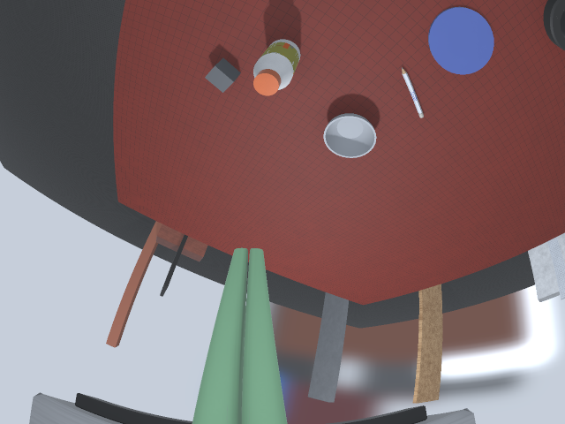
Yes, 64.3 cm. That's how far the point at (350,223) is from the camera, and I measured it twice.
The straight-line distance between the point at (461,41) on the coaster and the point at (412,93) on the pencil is 11.4 cm.
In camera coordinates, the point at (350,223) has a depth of 64.3 cm.
